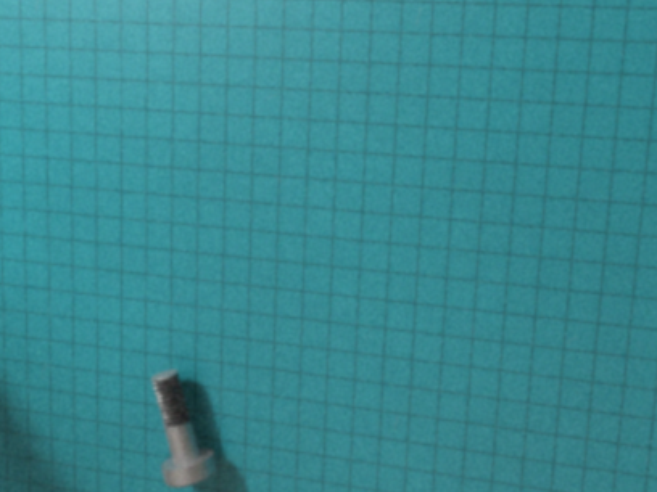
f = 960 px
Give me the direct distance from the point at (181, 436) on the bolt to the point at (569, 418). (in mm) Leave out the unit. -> 160
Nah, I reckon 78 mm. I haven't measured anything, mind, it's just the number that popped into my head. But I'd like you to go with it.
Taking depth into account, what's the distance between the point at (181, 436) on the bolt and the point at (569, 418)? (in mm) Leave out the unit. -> 160
